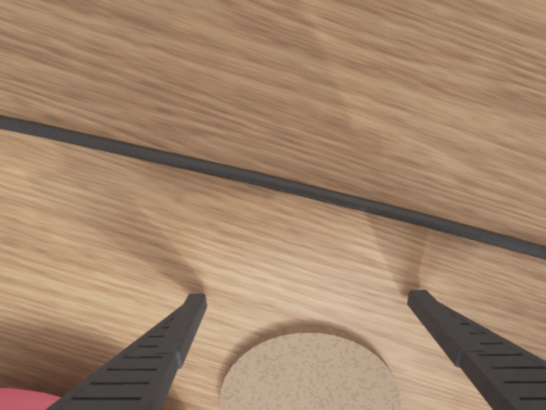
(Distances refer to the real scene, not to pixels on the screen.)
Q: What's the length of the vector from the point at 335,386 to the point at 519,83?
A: Going straight from the point at 335,386 to the point at 519,83 covers 0.145 m.
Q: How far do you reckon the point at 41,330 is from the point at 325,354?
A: Straight-line distance, the point at 41,330 to the point at 325,354: 0.14 m.
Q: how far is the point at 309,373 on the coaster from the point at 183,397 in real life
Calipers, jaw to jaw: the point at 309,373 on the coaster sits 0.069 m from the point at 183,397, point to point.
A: The distance from the point at 309,373 on the coaster to the point at 183,397 is 0.069 m.
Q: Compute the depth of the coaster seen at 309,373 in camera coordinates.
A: The camera is separated from the coaster seen at 309,373 by 0.103 m.
